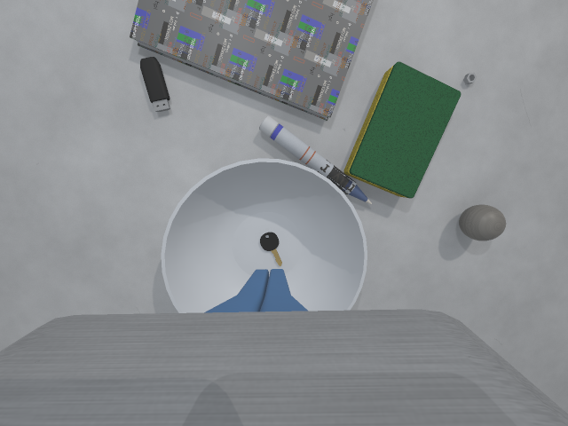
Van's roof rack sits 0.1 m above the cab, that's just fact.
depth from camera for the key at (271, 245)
0.263 m
